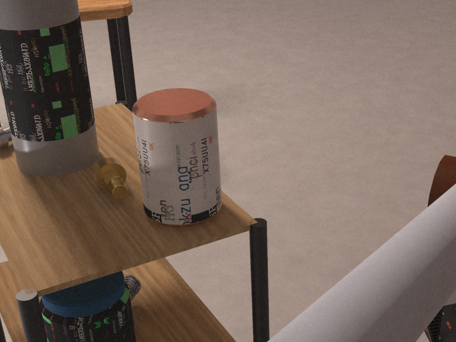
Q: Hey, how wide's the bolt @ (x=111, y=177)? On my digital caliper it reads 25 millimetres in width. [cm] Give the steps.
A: True span = 2.5 cm (from the question)
Answer: 2.5 cm
